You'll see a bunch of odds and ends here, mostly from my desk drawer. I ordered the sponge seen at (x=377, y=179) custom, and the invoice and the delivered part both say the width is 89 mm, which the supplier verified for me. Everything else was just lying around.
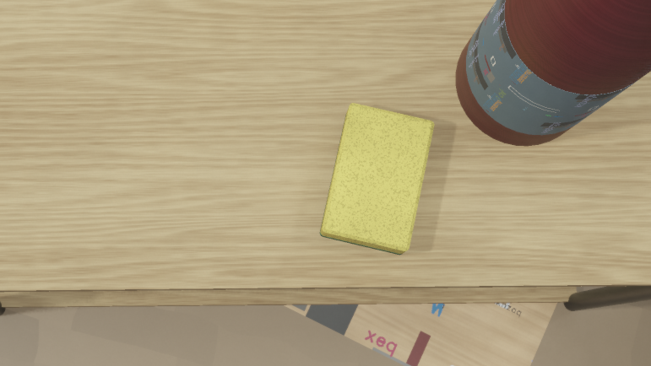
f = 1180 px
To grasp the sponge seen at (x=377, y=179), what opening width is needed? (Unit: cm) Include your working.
True span = 8.9 cm, as given
Answer: 8.9 cm
